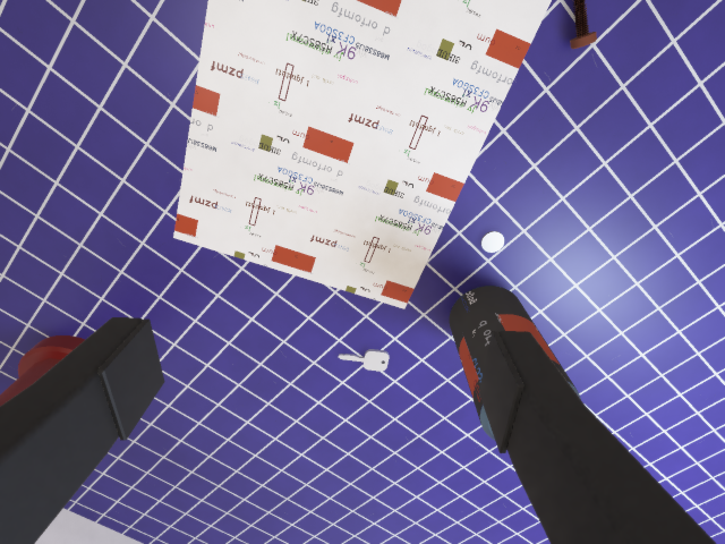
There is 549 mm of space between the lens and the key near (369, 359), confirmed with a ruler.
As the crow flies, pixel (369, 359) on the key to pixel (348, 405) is 94 mm.
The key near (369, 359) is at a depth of 549 mm.
